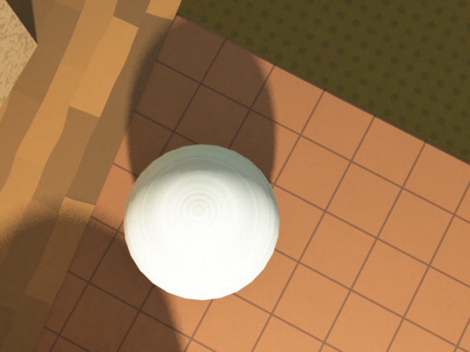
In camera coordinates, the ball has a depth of 10.6 inches.
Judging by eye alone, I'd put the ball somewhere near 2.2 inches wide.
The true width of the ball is 2.1 inches.
